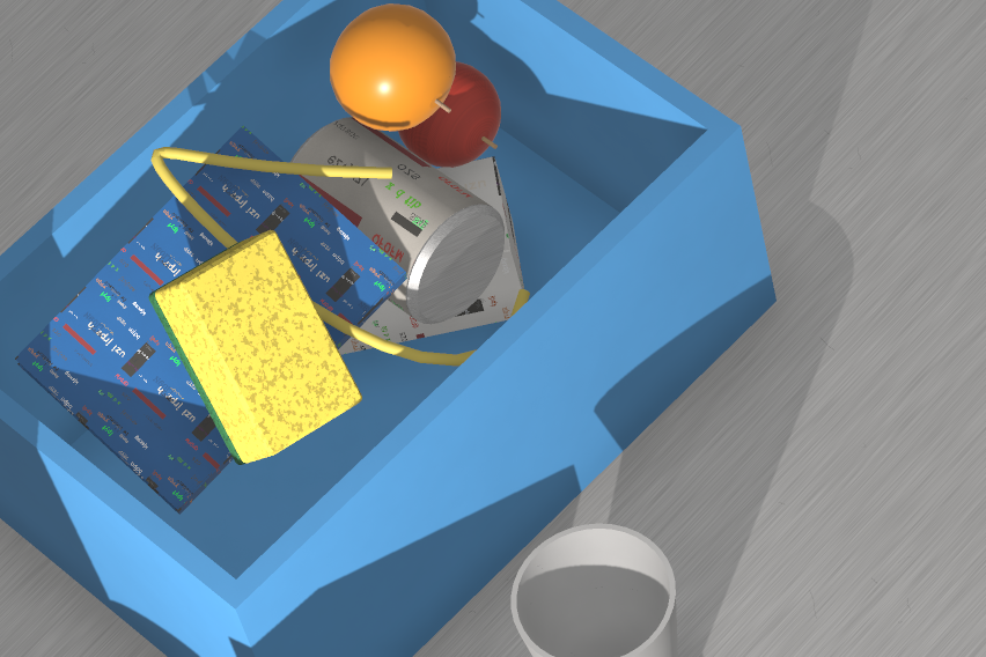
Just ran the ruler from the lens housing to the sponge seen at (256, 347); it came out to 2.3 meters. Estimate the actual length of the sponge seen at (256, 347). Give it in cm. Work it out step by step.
Depth = 230.0 cm, as given
Opposite edges: (209, 259), (303, 437)
Size in the image = √((303 − 209)² + (437 − 259)²) = 201 px
Focal length ≈ 4770 px
Physical size = depth × size in the image / focal length = 230.0 × 201 / 4770 = 9.7 cm
